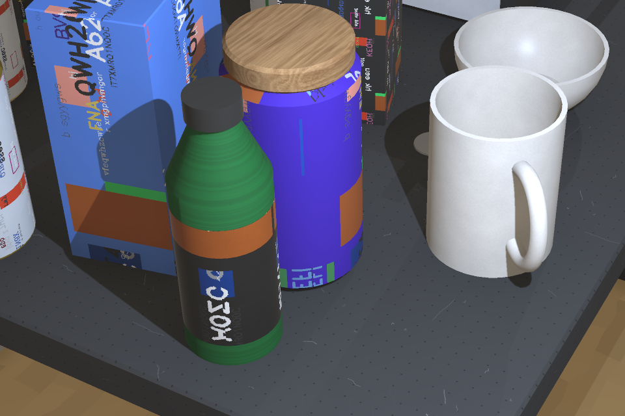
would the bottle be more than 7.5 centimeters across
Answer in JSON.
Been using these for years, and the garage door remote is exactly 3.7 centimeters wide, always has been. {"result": false}
